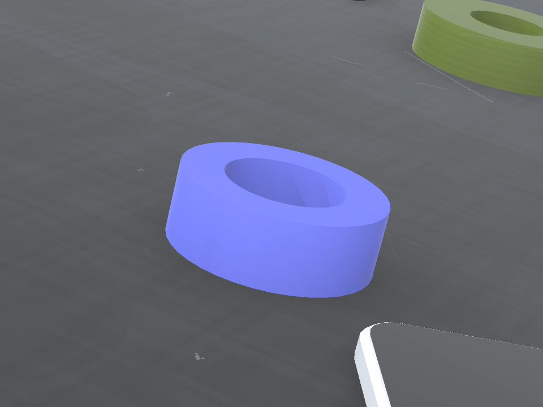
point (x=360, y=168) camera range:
0.49 m
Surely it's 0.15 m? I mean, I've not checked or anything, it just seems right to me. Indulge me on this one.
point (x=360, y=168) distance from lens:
0.49 m
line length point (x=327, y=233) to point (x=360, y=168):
0.11 m
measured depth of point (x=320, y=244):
0.38 m
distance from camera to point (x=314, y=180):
0.42 m
